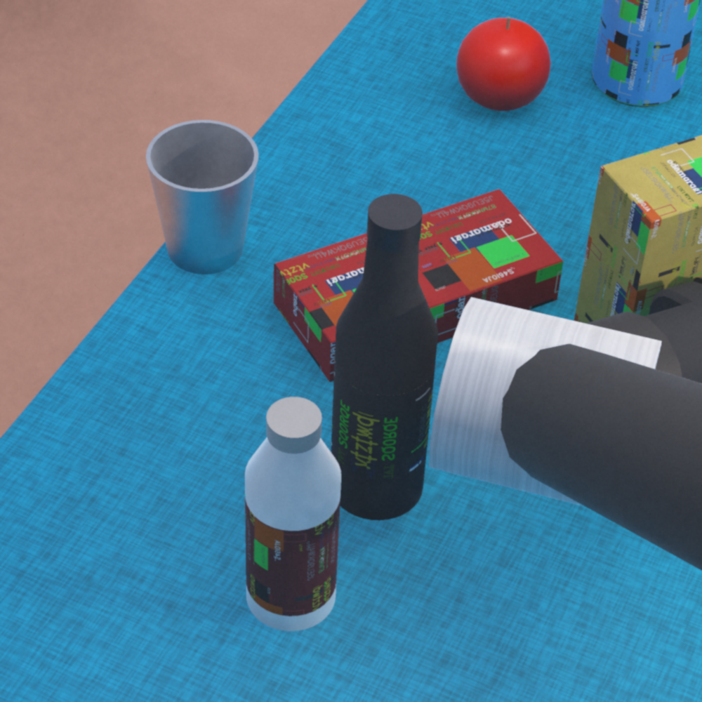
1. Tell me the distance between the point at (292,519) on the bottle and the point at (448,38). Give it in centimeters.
about 61.9 cm
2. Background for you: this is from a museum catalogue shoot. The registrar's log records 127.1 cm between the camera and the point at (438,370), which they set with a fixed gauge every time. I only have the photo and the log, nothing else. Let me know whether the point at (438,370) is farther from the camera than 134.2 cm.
no
